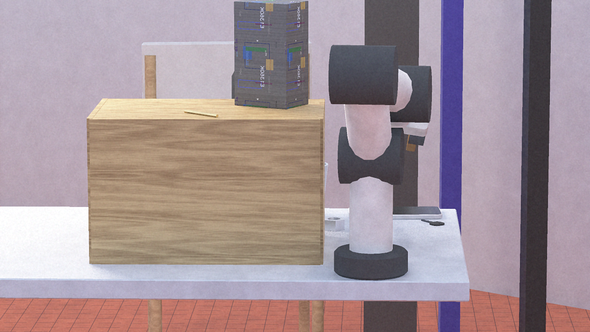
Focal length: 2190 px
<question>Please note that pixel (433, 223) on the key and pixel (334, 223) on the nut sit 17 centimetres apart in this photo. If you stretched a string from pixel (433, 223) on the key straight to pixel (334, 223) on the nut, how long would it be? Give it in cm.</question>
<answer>As the crow flies, pixel (433, 223) on the key to pixel (334, 223) on the nut is 17 centimetres.</answer>
